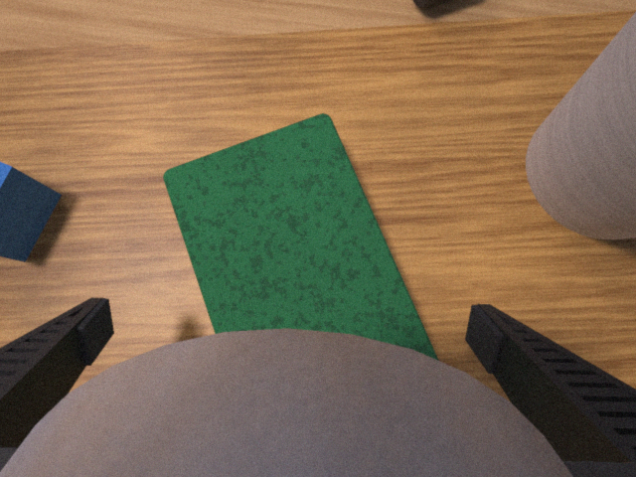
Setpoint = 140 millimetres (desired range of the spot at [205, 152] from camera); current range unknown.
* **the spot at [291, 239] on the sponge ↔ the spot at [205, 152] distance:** 64 millimetres
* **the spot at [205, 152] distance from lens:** 177 millimetres
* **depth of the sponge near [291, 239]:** 146 millimetres
